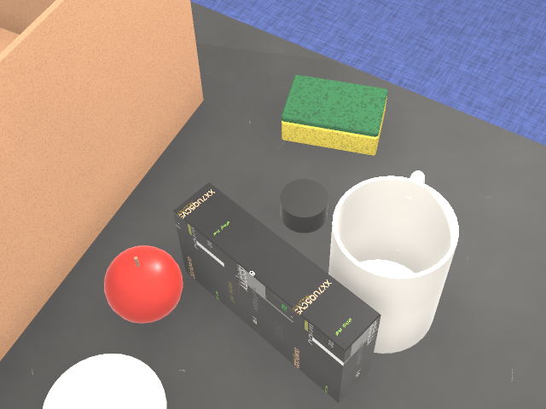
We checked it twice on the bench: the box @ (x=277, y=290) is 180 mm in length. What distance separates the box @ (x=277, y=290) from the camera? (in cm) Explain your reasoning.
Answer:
Actual size = 18.0 cm (from the question)
Endpoints: (180, 204), (369, 367)
Apparent size = sqrt((369 - 180)^2 + (367 - 204)^2) = 250 px
Focal length: about 760 px
Distance from the camera = focal length * actual size / apparent size = 760 * 18.0 / 250 = 54.7 cm
